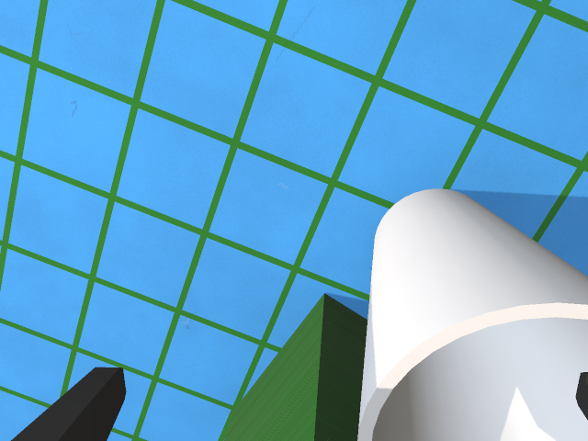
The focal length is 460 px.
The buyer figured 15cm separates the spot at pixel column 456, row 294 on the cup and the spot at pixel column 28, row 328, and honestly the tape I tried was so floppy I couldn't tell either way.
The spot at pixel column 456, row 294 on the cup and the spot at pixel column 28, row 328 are 22.4cm apart.
